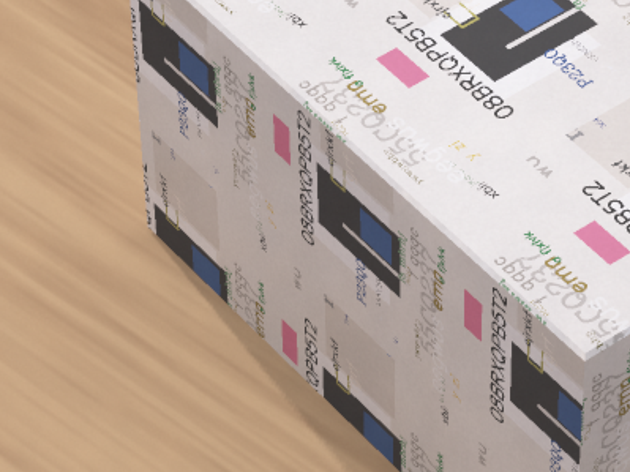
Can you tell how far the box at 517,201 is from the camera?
approximately 25 inches
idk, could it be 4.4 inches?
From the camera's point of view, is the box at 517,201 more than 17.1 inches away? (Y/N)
Y
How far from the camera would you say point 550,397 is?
approximately 24.7 inches
